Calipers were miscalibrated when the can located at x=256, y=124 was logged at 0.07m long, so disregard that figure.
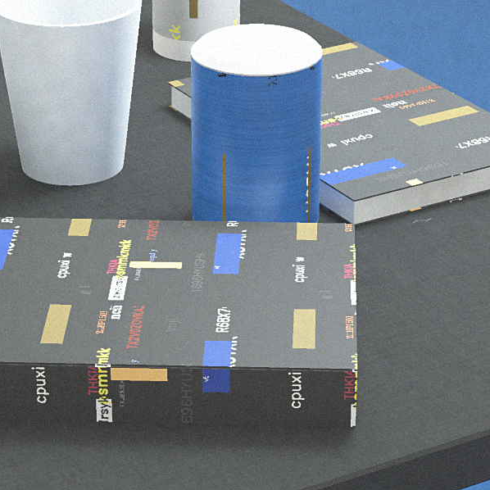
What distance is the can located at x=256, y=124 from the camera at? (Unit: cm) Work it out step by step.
Physical size ≈ 11.4 cm
Edge pixels: (256, 24), (256, 221)
Apparent size = 221 - 24 = 197 px
Focal length ≈ 2180 px
Distance from the camera = focal length × physical size / apparent size = 2180 × 11.4 / 197 = 126.2 cm
